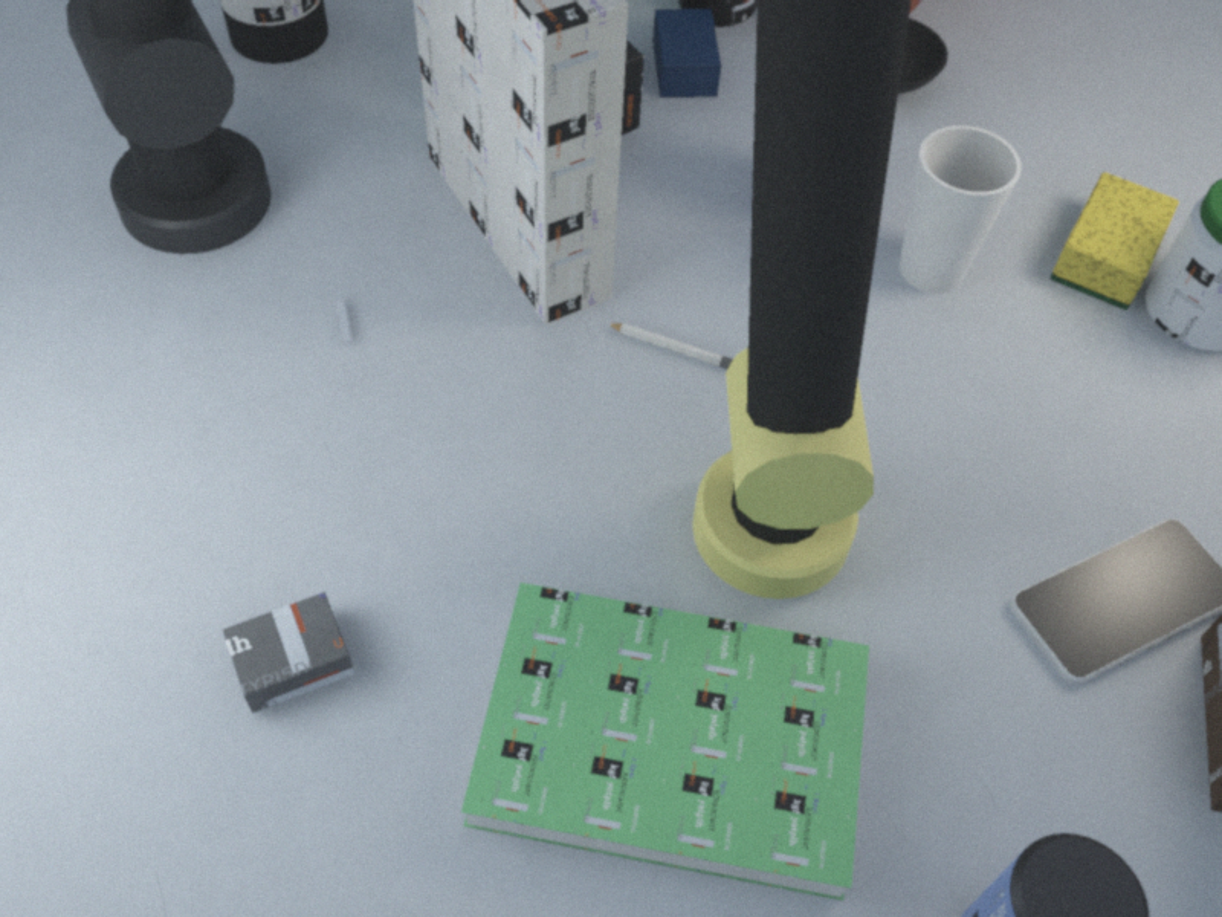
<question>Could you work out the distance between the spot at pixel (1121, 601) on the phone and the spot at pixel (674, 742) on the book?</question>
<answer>~31.7 centimeters</answer>
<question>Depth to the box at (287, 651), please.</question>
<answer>~76.3 centimeters</answer>
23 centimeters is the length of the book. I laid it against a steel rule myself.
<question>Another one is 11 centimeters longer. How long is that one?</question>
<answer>34 centimeters</answer>
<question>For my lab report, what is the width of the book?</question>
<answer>~15.9 centimeters</answer>
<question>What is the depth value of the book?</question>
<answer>~77.4 centimeters</answer>
